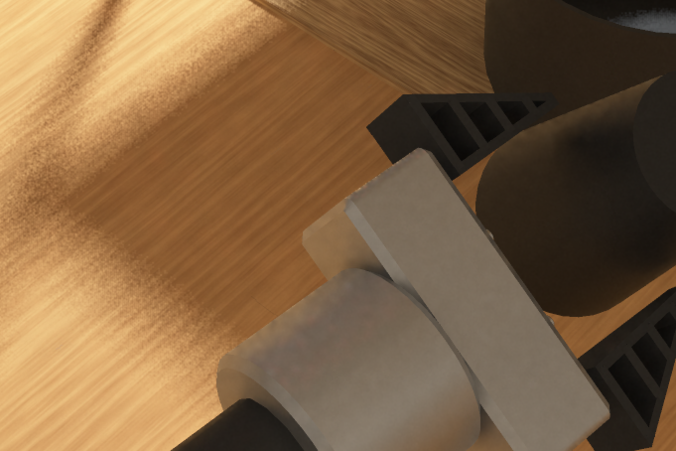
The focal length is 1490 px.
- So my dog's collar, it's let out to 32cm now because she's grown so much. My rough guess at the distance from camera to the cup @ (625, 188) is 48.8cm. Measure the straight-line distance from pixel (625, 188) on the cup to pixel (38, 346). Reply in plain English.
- I'd say 41.8cm.
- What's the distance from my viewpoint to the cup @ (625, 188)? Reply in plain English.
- I'd say 47.5cm.
